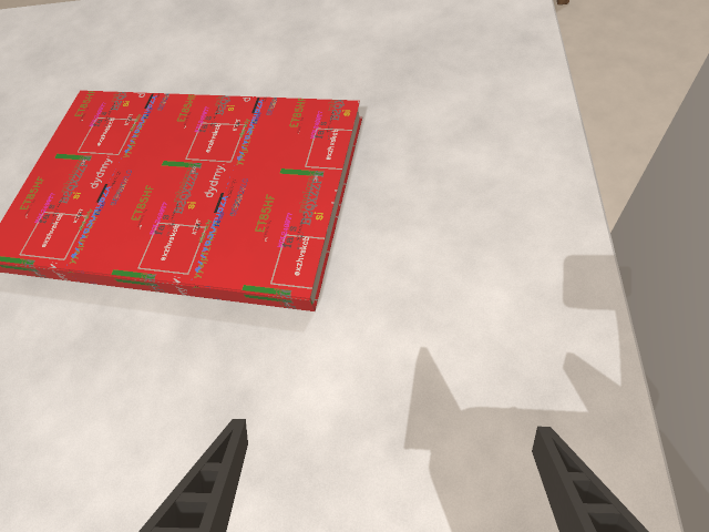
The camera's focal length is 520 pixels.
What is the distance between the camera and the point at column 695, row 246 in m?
0.635 m.

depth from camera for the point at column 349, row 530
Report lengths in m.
0.267 m.

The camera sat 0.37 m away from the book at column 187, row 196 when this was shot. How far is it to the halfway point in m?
0.185 m.

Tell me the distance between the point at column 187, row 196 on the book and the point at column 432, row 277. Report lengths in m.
0.183 m.

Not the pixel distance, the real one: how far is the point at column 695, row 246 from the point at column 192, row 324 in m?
0.609 m.

